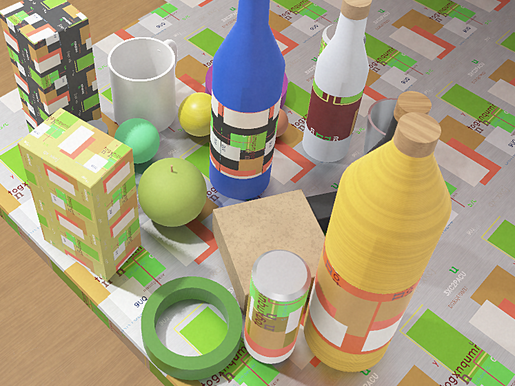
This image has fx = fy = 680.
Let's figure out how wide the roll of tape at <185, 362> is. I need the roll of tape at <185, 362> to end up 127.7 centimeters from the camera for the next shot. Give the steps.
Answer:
Depth ~ 68.7 cm
Endpoints: (141, 328), (241, 328)
Size in pixels = 241 - 141 = 100 px
Actual size = depth * size in pixels / focal length = 68.7 * 100 / 680 = 10.1 cm
